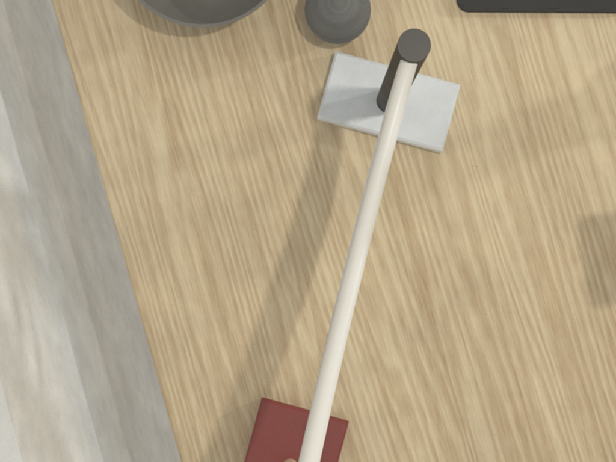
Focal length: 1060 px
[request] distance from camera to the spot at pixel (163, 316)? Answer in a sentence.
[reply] I'd estimate 916 mm.
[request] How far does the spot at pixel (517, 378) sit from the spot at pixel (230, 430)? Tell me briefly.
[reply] roughly 252 mm
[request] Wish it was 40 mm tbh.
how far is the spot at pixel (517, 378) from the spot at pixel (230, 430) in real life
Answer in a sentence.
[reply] The distance is about 252 mm.
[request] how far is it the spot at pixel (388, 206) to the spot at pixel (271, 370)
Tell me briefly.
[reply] Close to 175 mm.
